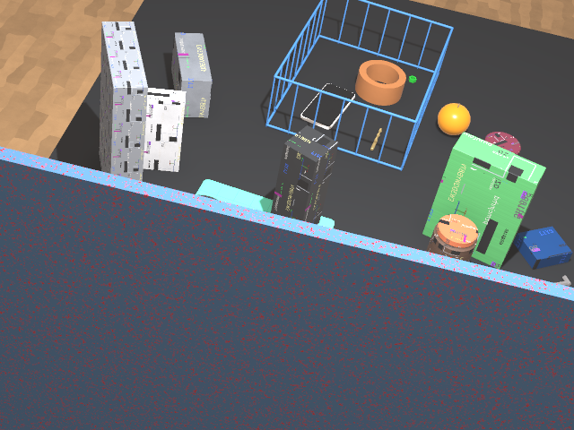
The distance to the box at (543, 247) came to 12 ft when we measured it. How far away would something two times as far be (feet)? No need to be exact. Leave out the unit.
24
